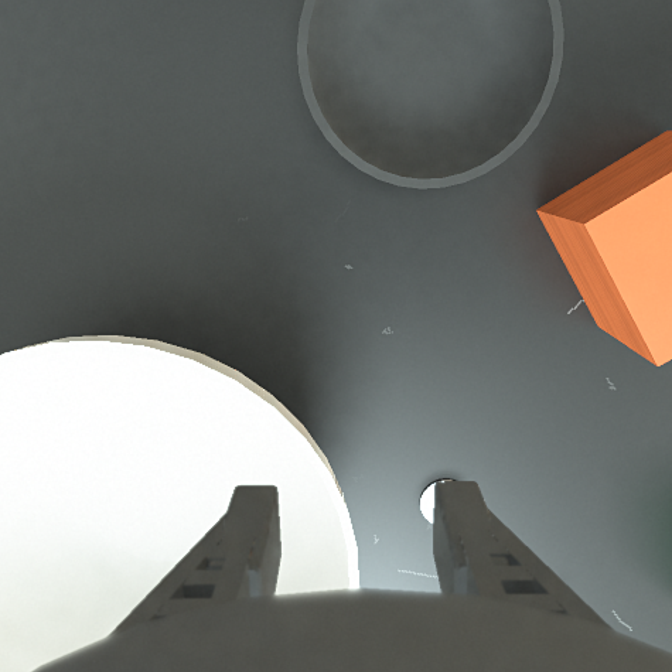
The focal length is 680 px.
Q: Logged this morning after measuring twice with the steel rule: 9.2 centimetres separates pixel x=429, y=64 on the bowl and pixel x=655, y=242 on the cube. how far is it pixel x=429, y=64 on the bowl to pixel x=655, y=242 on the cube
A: 9.2 centimetres
